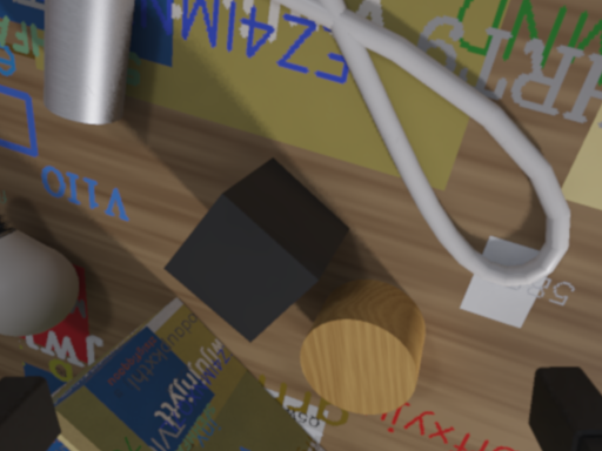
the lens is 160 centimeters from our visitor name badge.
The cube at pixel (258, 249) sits 12.3 centimeters from the camera.
